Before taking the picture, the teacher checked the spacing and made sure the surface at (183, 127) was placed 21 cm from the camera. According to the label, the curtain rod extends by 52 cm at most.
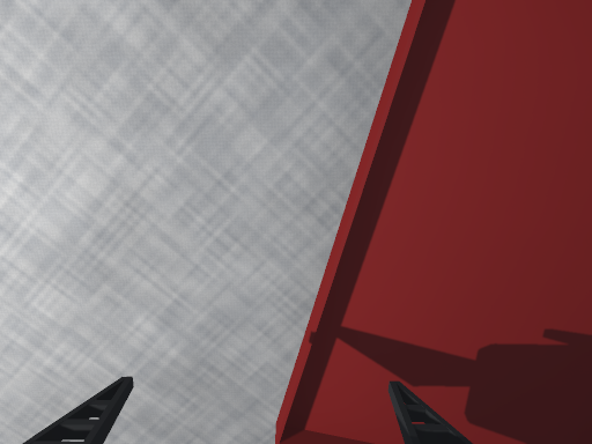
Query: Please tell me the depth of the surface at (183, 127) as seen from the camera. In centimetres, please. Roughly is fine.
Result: It's 21 cm.
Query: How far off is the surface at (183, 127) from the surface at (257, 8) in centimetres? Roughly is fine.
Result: I get 8 cm.
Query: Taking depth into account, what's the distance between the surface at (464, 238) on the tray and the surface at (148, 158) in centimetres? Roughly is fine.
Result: I get 20 cm.
